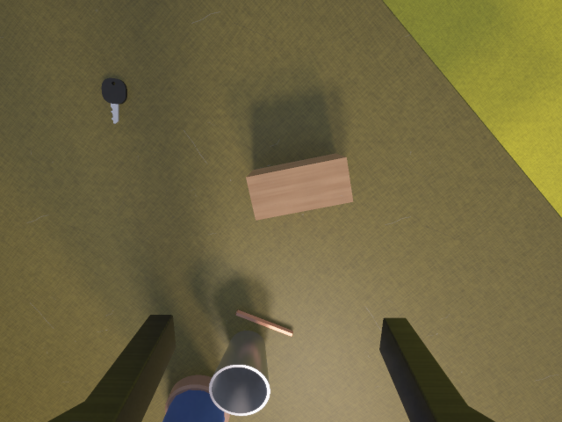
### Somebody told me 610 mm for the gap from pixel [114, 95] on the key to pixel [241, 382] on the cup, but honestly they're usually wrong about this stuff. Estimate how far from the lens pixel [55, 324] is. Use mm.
Estimated at 419 mm.

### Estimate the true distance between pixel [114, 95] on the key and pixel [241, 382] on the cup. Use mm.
I get 374 mm.

